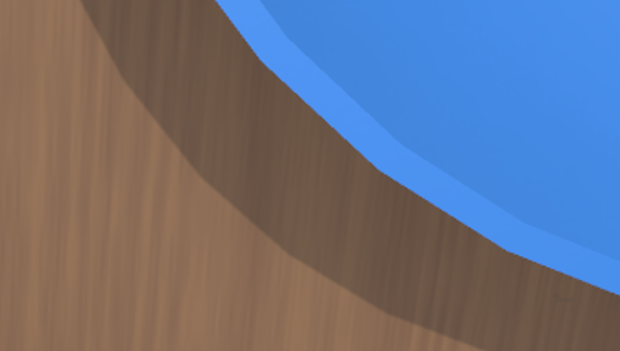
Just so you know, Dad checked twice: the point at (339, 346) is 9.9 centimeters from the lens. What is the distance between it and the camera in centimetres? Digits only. 9.9
